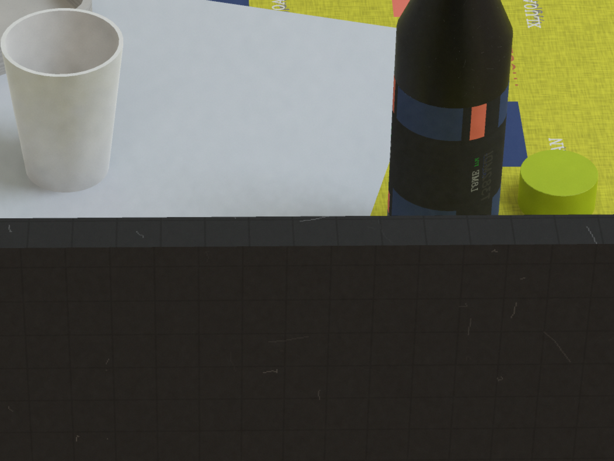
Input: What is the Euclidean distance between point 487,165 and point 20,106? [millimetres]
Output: It's about 334 millimeters.
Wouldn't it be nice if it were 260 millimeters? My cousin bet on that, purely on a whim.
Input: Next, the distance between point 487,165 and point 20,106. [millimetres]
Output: I get 334 millimeters.
